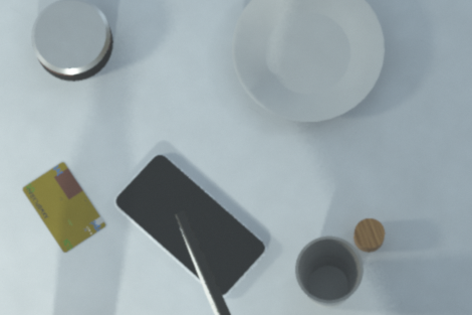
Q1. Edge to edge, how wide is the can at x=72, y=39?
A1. 0.08 meters

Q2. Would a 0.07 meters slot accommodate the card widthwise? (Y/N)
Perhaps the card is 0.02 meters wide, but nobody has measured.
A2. Y

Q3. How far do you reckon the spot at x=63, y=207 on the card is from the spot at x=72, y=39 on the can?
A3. 0.18 meters

